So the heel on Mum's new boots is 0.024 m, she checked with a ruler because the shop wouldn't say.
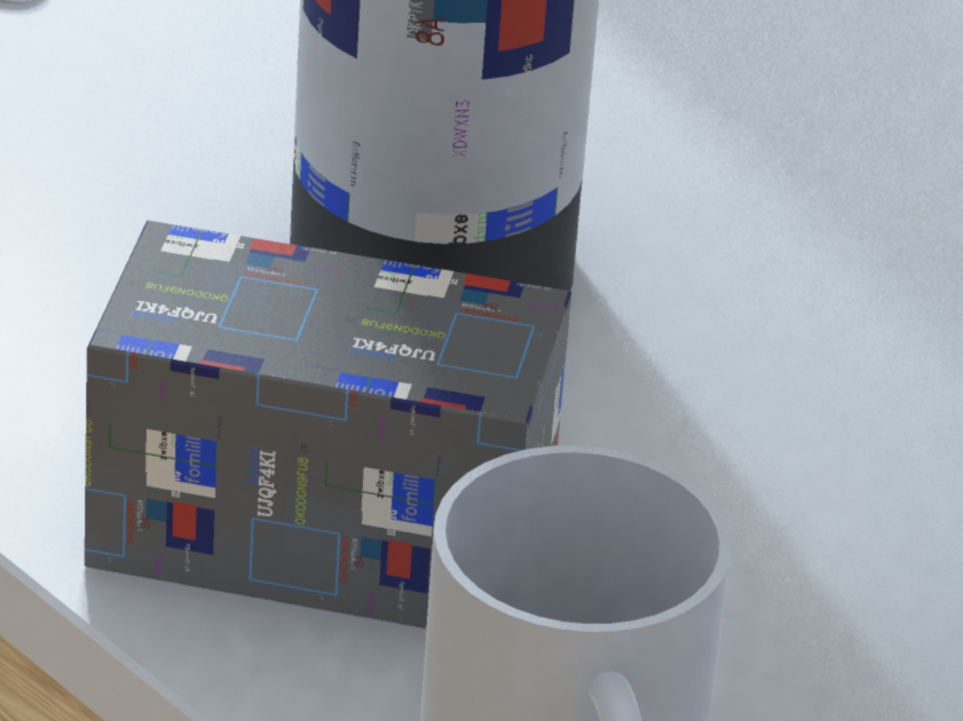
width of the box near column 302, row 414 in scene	0.11 m
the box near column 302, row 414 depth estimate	1.25 m
